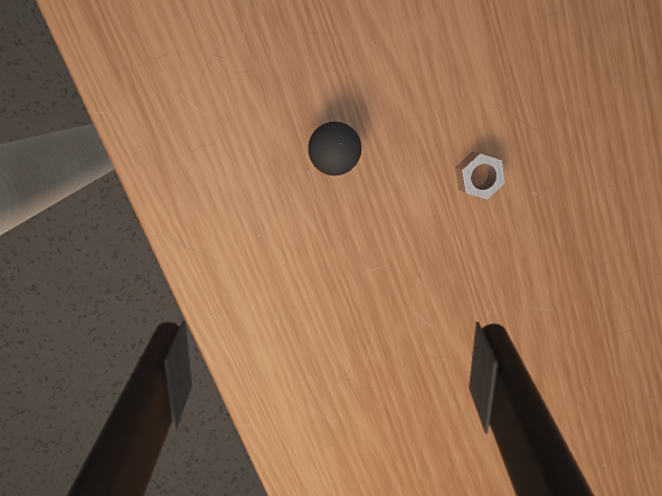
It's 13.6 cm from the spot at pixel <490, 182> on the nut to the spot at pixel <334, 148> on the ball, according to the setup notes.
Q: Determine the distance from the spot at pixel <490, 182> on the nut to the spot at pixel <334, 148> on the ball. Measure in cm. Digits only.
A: 13.6
